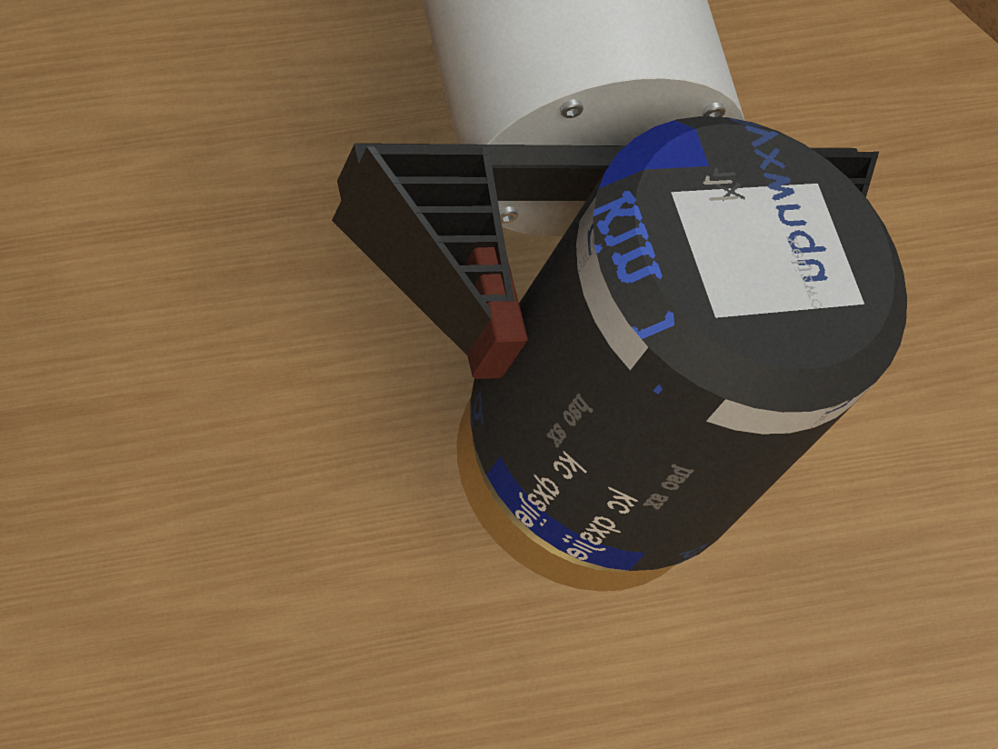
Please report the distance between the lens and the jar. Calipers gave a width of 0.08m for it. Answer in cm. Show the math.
True size = 8.0 cm (your figure)
Opposite edges: (539, 272), (807, 450)
Apparent size = sqrt((807 - 539)**2 + (450 - 272)**2) = 322 px
Focal length ~ 2050 px
Distance from the camera = focal length * true size / apparent size = 2050 * 8.0 / 322 = 50.9 cm
